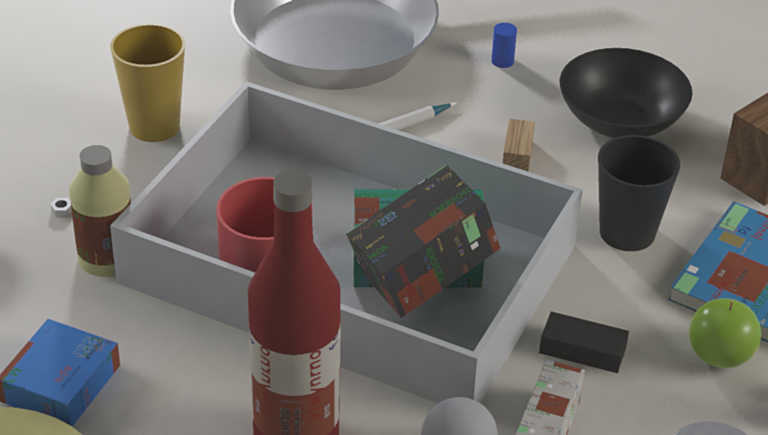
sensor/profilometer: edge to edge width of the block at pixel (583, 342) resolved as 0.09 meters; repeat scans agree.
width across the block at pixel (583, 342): 0.09 meters
